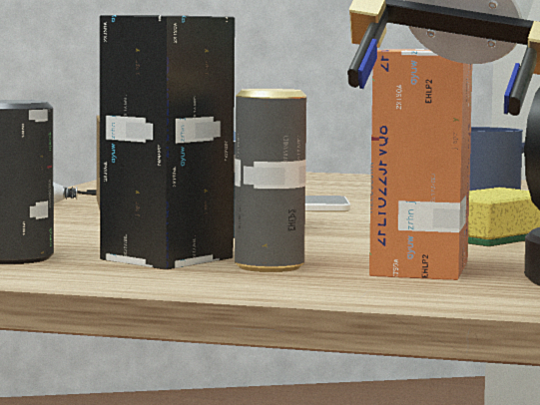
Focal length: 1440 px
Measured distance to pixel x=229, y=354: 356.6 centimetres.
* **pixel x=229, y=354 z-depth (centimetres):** 356.6
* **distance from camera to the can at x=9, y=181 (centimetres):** 96.8
